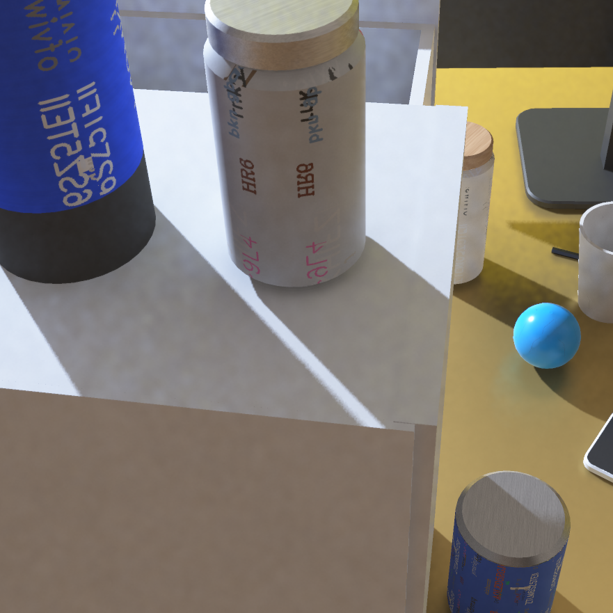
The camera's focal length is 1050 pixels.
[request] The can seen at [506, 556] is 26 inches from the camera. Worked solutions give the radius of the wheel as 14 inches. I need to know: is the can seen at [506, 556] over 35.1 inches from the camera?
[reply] No
